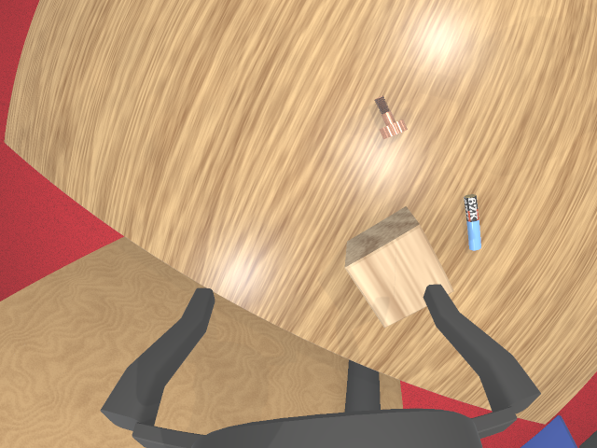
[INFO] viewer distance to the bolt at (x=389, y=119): 0.19 meters.
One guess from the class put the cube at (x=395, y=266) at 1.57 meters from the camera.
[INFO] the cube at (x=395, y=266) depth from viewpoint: 0.18 meters.
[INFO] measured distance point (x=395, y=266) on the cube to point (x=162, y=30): 0.28 meters.
